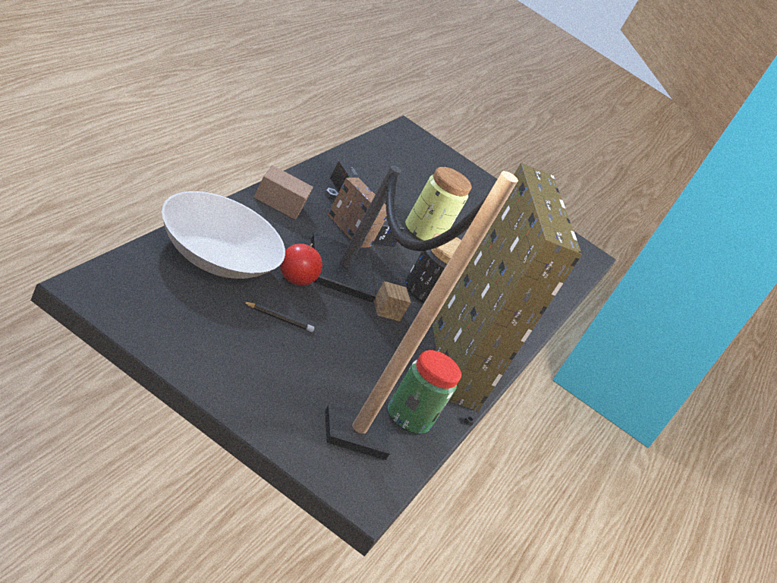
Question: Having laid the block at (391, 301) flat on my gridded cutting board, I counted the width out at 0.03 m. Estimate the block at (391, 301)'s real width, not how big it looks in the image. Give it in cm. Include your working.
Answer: Physical size ~ 3.0 cm (your figure)
So the width is 3.0 cm.
